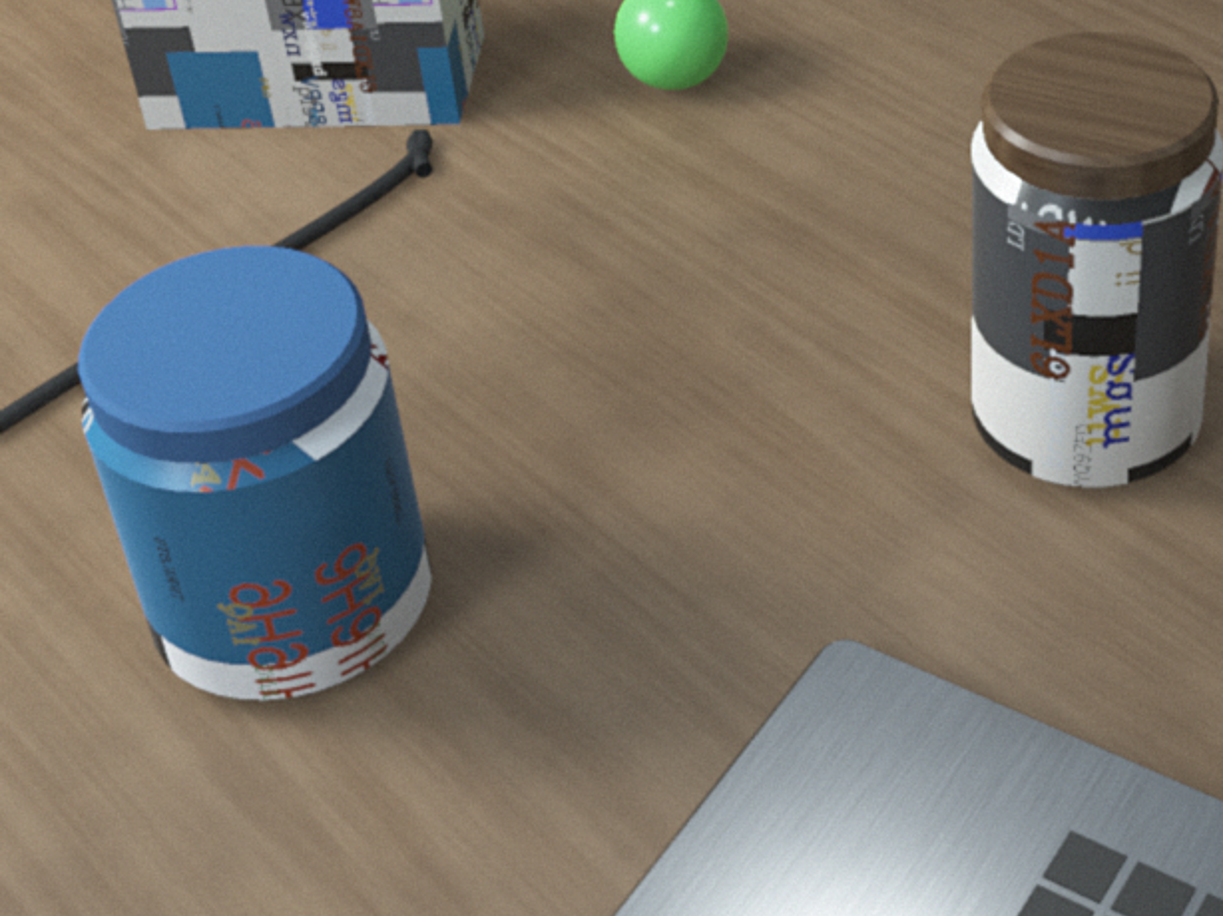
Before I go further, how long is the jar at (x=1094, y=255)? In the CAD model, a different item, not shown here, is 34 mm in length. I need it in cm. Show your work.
Distance from the camera ≈ 67.1 cm
Endpoints: (1098, 32), (1098, 484)
Size in the image = 484 − 32 = 452 px
Focal length ≈ 2230 px
Actual size = distance from the camera × size in the image ÷ focal length = 67.1 × 452 ÷ 2230 = 13.6 cm
